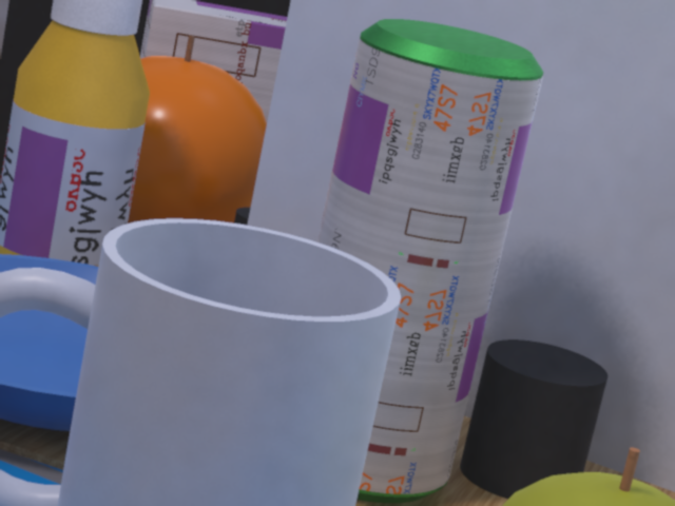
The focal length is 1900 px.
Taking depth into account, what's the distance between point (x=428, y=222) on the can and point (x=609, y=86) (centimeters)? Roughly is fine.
10
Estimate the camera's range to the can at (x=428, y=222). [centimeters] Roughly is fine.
52
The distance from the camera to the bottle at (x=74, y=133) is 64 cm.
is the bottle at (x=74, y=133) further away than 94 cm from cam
Nope.
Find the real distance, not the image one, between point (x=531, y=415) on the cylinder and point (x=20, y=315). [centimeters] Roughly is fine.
17
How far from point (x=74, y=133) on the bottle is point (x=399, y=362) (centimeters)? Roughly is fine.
17
